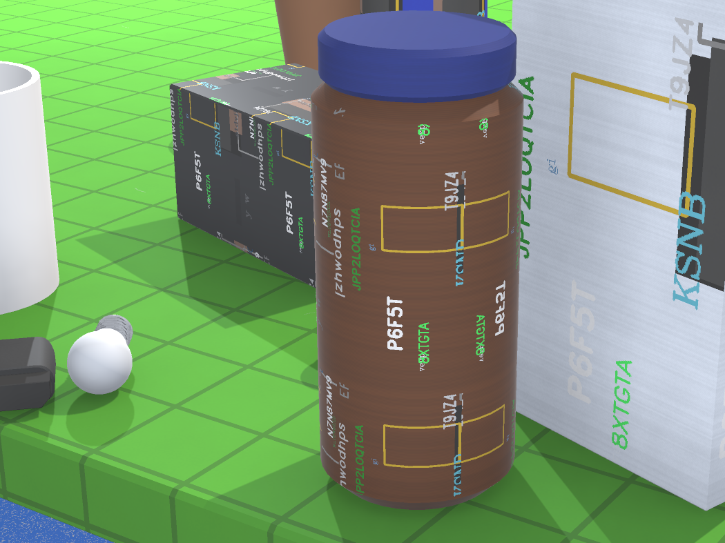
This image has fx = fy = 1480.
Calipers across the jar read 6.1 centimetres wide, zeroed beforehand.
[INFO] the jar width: 6.1 centimetres.
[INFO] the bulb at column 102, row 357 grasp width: 2.1 centimetres.
